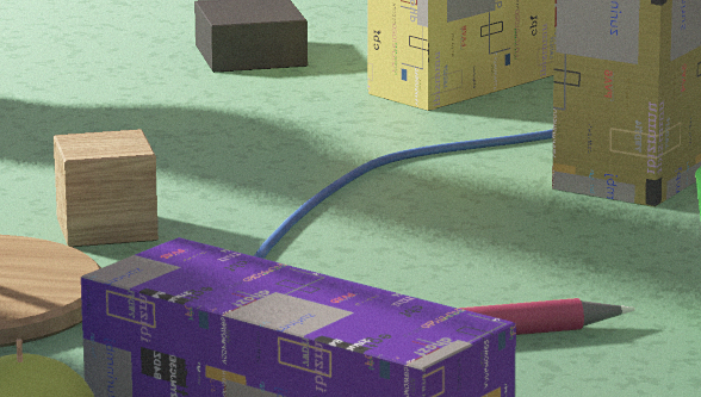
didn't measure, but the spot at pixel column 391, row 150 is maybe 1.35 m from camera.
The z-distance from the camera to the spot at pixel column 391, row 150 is 1.81 m.
